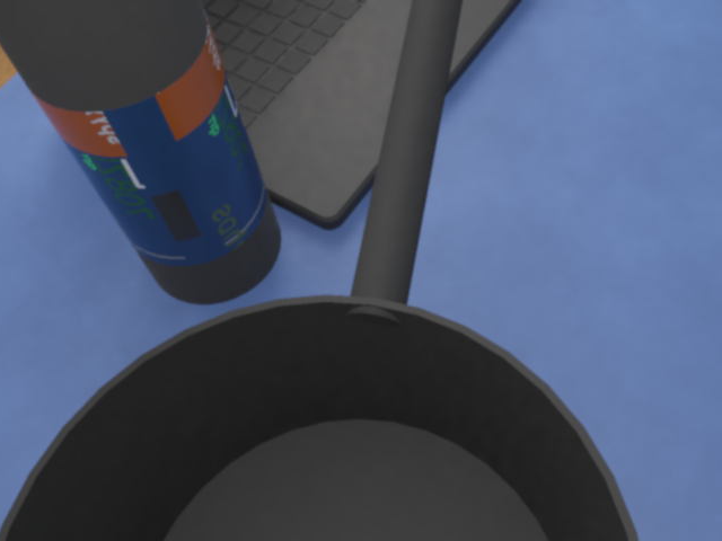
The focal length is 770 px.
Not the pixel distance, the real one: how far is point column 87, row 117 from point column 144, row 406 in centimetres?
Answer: 11.1
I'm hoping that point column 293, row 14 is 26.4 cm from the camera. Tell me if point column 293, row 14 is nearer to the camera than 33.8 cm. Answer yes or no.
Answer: no
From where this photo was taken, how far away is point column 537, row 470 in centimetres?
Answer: 29.8
